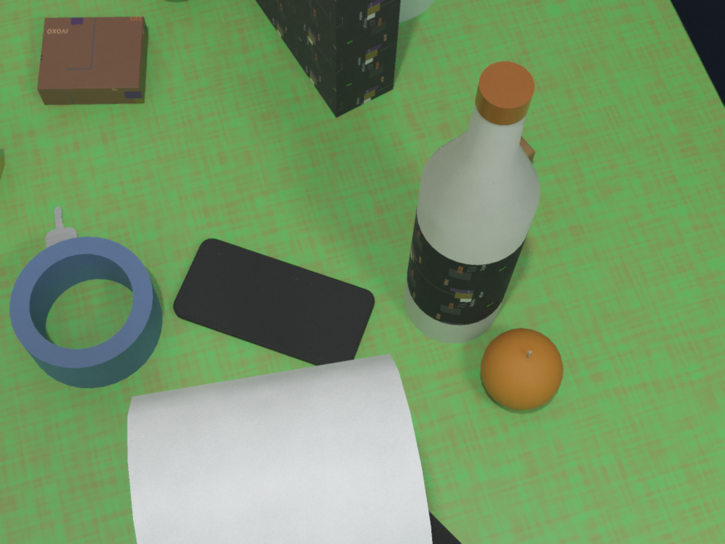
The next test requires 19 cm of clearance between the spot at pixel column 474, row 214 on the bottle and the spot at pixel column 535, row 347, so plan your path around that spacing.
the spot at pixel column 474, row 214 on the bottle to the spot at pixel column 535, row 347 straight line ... 16.5 cm
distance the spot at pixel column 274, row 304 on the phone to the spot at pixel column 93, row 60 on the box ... 26.6 cm
